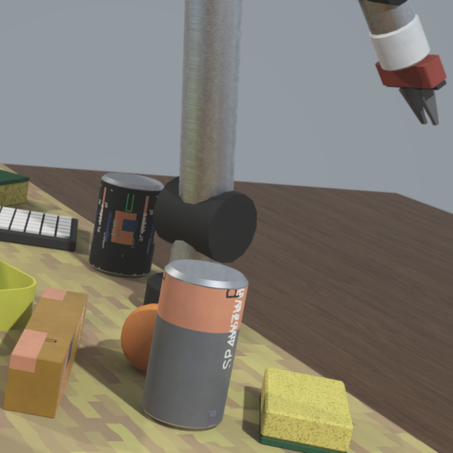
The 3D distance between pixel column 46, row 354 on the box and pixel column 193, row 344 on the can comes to 11.2 centimetres.
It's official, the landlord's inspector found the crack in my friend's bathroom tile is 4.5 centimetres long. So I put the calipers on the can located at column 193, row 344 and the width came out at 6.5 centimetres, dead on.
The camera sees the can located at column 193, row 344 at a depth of 82.1 centimetres.
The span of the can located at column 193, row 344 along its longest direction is 13.2 centimetres.
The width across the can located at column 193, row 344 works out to 6.5 centimetres.
